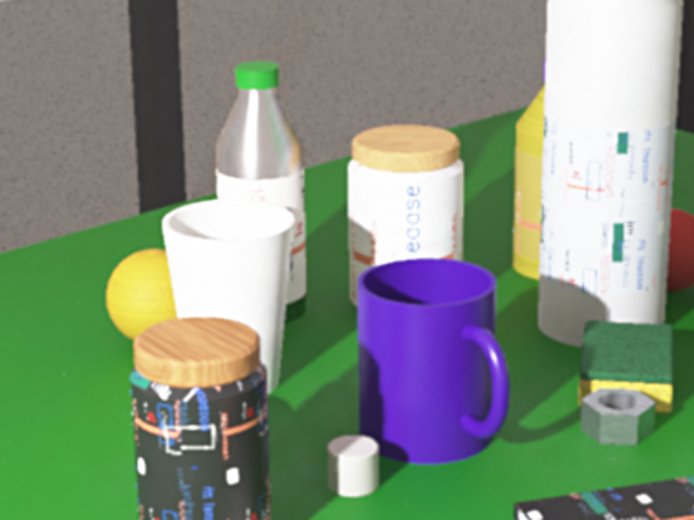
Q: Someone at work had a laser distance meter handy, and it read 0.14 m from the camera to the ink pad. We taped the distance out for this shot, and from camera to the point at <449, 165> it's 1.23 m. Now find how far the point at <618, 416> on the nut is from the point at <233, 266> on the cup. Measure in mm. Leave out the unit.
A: 253
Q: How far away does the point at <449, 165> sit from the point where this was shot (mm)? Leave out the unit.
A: 1230
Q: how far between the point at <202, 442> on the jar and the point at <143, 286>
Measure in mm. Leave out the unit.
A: 303
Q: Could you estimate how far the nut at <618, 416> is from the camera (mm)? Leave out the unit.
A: 1060
